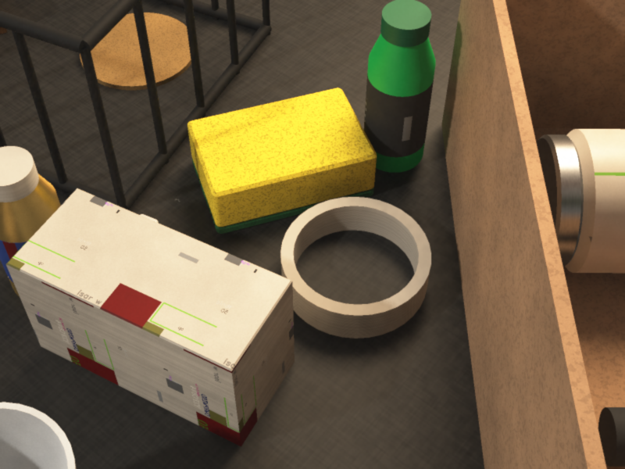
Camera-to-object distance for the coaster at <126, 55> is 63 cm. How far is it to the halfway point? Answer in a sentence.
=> That comes to 31.5 cm.
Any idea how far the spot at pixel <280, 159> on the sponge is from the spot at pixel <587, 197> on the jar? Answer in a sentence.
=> It comes to 17.2 cm.
